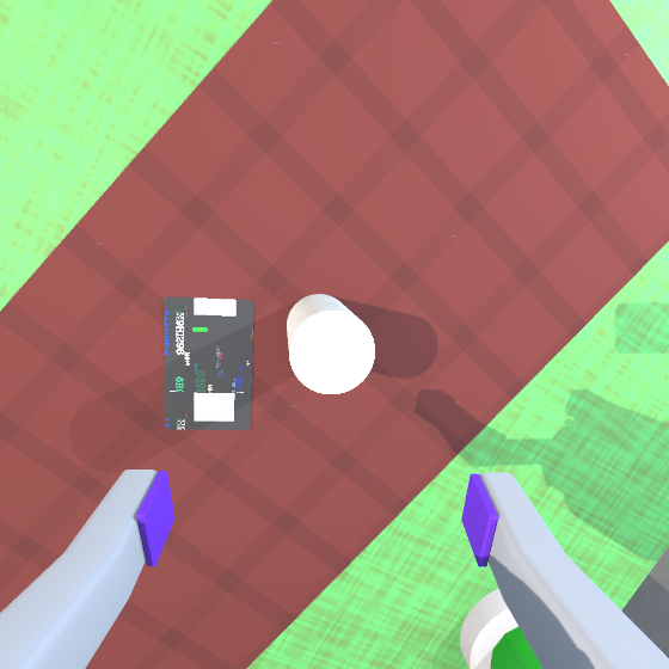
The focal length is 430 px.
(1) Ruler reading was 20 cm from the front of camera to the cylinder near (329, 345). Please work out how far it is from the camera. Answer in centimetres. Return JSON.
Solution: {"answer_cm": 20}
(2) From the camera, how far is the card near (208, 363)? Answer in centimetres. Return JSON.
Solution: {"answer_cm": 27}
